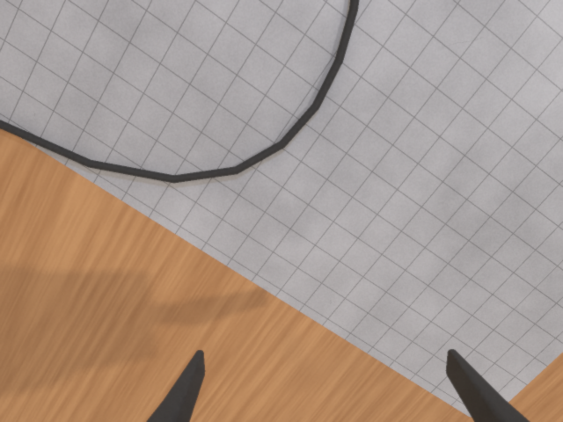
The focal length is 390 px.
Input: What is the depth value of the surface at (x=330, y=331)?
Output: About 206mm.
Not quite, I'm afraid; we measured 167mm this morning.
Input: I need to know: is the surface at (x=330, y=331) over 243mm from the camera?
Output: No.
